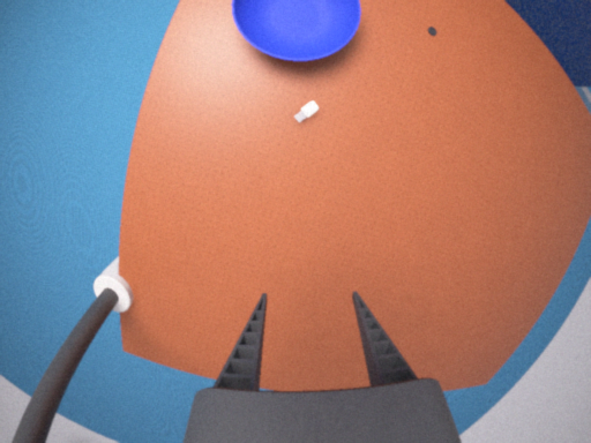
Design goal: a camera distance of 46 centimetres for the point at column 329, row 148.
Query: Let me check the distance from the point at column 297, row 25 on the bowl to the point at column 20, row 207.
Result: About 190.8 centimetres
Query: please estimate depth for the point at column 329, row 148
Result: About 39.3 centimetres
